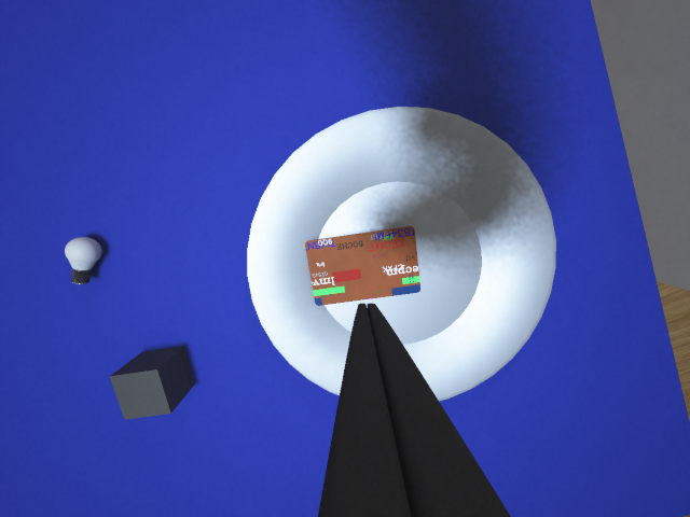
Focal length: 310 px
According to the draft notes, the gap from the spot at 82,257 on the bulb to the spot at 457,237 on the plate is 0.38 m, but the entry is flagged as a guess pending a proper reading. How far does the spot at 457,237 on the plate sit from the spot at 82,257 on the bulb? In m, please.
0.289 m

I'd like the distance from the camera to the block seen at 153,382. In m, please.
0.24 m

